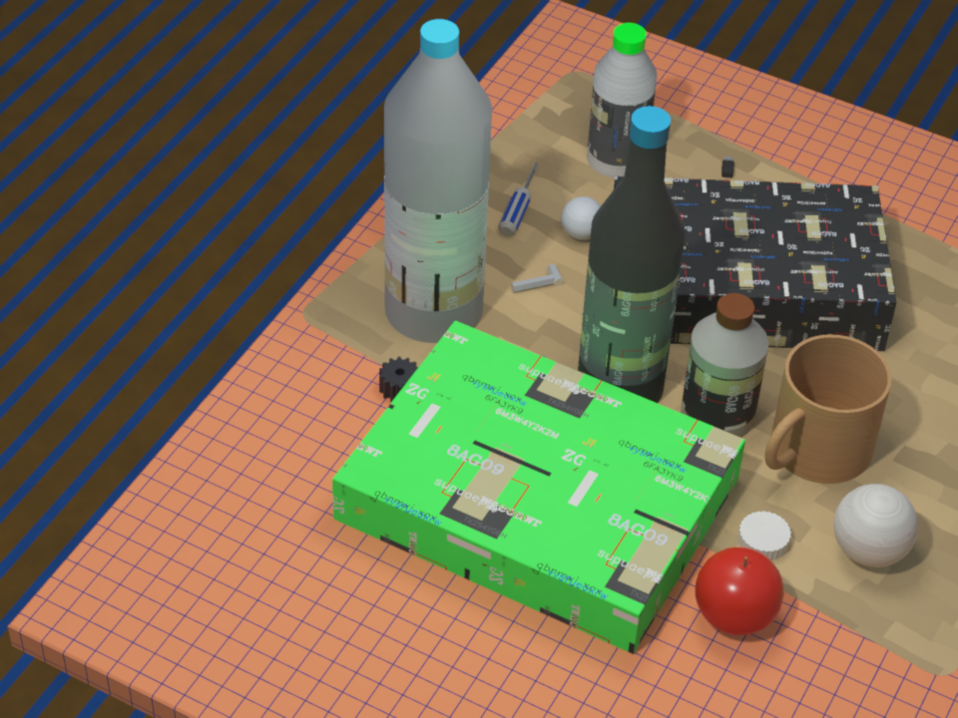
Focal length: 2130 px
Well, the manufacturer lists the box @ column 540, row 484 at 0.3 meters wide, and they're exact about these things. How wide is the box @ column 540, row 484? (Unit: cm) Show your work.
Physical size = 30.0 cm (given)
Answer: 30.0 cm
